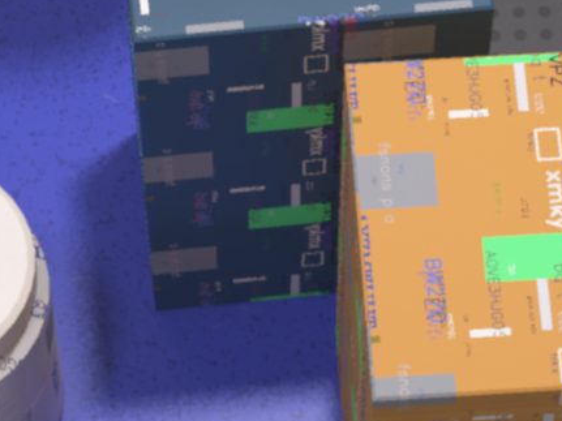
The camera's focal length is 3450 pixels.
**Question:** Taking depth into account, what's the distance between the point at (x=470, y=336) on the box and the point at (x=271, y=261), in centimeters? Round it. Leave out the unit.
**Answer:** 18

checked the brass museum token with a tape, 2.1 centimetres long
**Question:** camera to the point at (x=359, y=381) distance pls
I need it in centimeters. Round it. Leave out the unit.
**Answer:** 94

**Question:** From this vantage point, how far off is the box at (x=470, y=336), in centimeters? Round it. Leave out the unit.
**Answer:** 88

